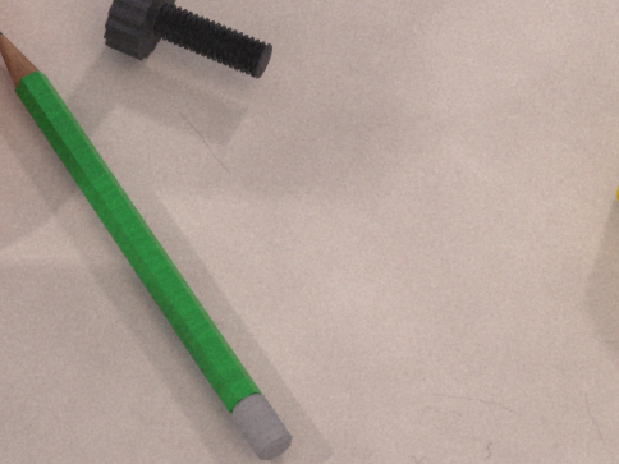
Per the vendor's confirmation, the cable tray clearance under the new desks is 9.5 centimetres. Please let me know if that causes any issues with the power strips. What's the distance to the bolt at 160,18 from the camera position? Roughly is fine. In camera coordinates, the bolt at 160,18 has a depth of 55 centimetres.
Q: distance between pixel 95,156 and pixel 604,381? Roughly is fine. The straight-line distance between pixel 95,156 and pixel 604,381 is 14 centimetres.
